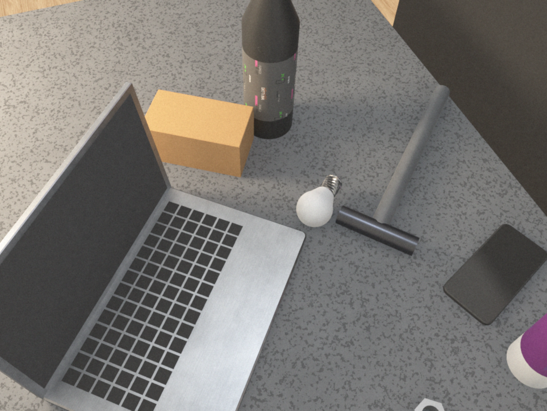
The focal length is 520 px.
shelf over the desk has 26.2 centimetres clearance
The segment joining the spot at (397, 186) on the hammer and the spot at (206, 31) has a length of 47 centimetres.
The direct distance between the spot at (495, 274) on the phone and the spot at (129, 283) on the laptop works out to 47 centimetres.
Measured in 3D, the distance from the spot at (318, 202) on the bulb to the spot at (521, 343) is 28.9 centimetres.
